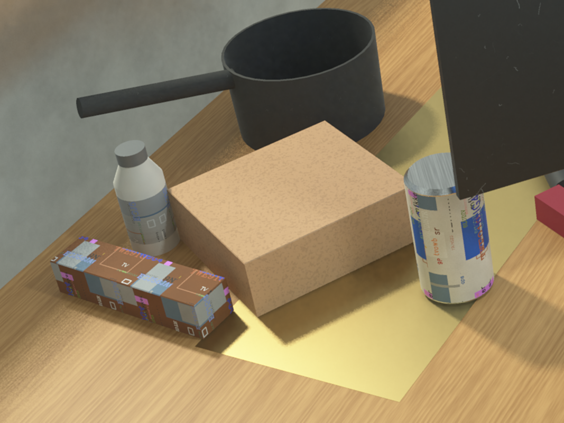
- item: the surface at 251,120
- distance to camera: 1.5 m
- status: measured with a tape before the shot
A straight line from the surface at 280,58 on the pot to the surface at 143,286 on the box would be 0.43 m long.
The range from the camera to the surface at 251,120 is 1.5 m.
